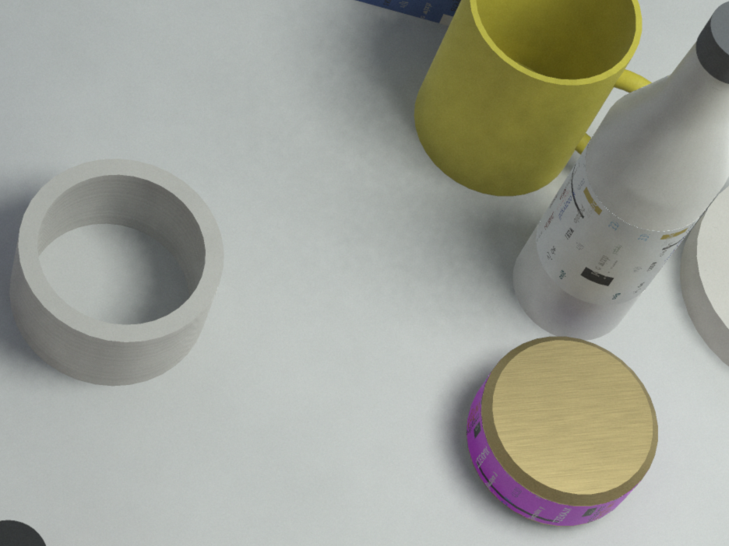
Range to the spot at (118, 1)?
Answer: About 43.3 in.
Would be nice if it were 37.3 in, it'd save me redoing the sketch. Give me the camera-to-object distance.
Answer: Roughly 43.3 in from the viewpoint.
